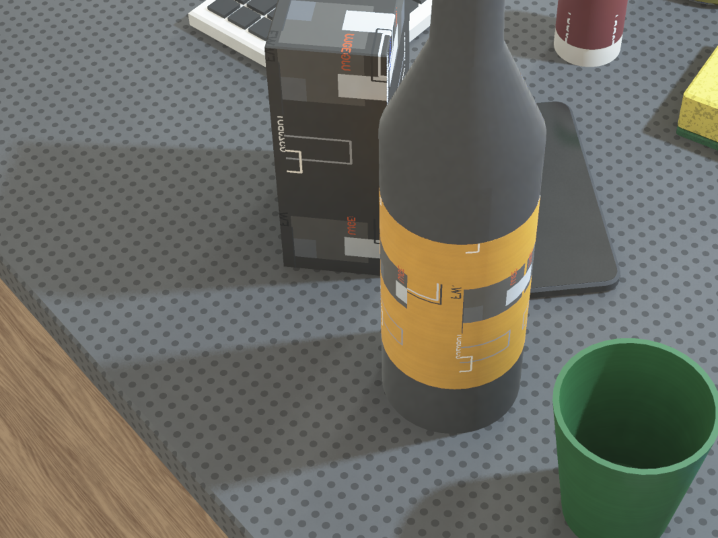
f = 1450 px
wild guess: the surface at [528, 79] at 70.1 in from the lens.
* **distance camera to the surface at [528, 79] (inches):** 37.7
